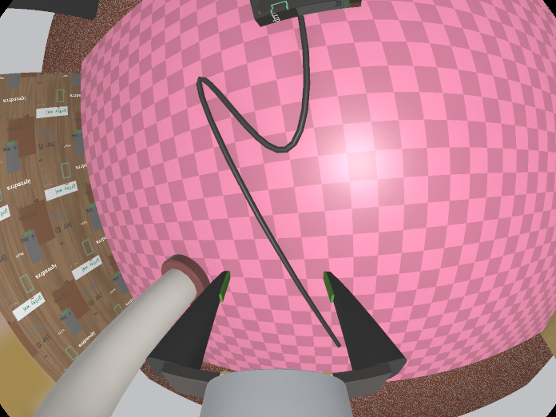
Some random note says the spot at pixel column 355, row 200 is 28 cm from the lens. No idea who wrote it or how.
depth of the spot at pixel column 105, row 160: 29 cm
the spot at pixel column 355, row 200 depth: 21 cm
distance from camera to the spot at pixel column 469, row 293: 20 cm
